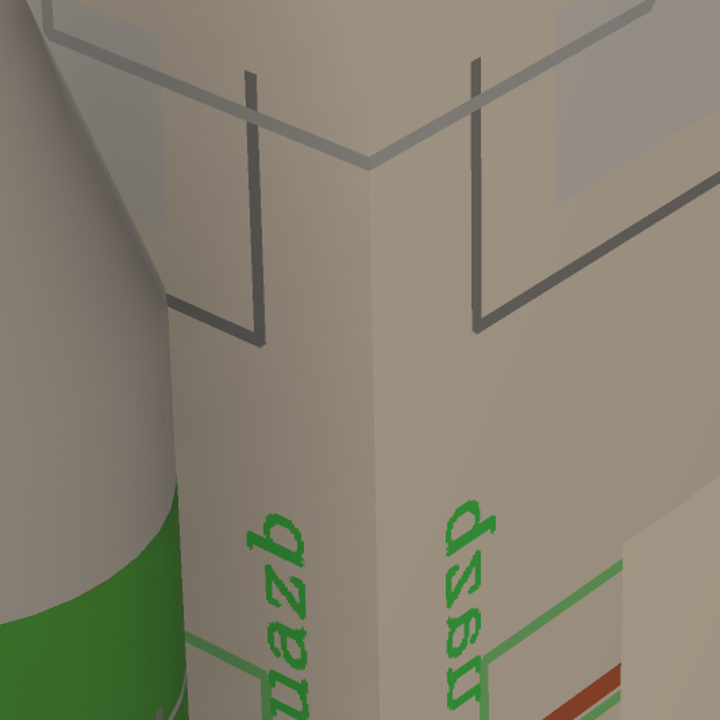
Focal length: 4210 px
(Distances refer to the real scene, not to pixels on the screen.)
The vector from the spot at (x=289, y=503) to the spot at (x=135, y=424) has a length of 4.2 centimetres.
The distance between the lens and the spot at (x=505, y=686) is 52.7 centimetres.
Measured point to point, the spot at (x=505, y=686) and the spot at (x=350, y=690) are 2.7 centimetres apart.
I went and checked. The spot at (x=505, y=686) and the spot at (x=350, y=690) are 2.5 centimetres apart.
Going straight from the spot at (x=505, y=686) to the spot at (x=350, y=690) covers 2.5 centimetres.
